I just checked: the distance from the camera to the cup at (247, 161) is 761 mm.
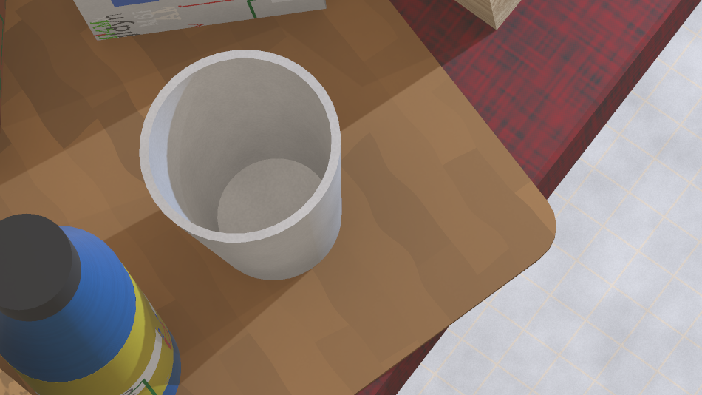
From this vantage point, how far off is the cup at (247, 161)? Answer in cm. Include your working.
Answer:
Distance = 76.1 cm, as given
So the depth is 76.1 cm.
